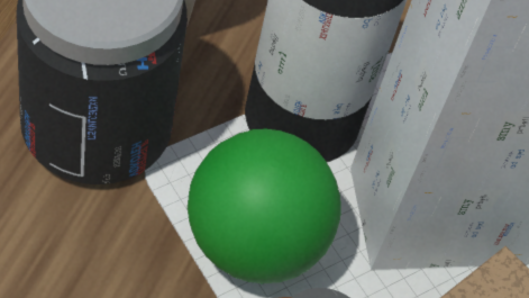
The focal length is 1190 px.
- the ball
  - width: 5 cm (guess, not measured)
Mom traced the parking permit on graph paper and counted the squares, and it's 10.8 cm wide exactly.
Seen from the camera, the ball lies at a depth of 50.5 cm.
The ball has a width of 6.6 cm.
